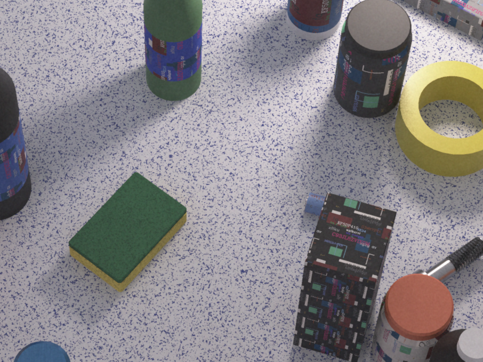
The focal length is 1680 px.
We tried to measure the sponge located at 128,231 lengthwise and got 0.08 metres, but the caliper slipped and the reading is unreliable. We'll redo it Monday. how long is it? ~0.11 metres
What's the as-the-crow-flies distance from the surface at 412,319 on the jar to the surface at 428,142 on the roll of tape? ~0.24 metres
